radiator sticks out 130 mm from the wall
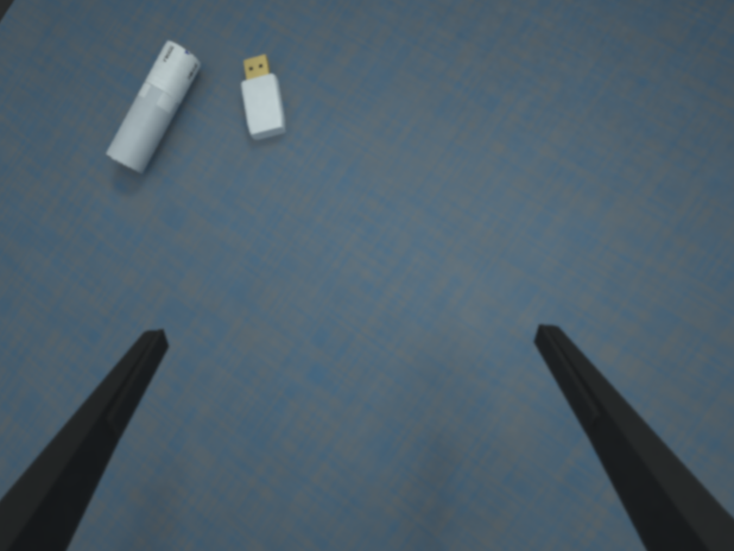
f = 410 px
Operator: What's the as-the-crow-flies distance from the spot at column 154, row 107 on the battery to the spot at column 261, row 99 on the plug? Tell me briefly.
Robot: Somewhere around 53 mm.
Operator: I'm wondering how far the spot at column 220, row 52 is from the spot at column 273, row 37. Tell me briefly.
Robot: Around 30 mm.
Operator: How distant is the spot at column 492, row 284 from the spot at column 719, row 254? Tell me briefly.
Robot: About 93 mm apart.
